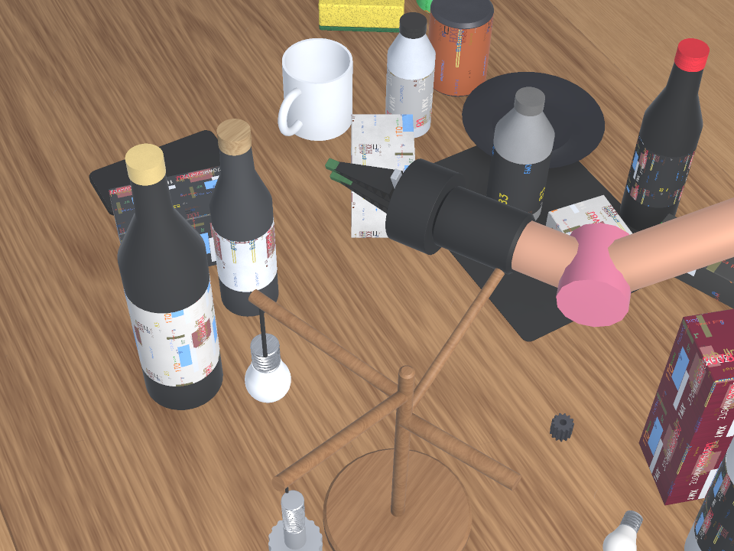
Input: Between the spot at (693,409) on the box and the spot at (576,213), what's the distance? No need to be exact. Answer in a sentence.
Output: Measured in 3D, the distance from the spot at (693,409) on the box to the spot at (576,213) is 34 cm.
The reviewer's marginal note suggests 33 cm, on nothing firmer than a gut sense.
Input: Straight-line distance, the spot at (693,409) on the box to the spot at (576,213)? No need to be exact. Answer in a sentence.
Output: Taking depth into account, the spot at (693,409) on the box and the spot at (576,213) are 34 cm apart.
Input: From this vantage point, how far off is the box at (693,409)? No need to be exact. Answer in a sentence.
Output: The distance from the camera to the box at (693,409) is 98 cm.
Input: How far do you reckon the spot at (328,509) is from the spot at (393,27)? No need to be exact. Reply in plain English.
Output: Straight-line distance, the spot at (328,509) to the spot at (393,27): 69 cm.
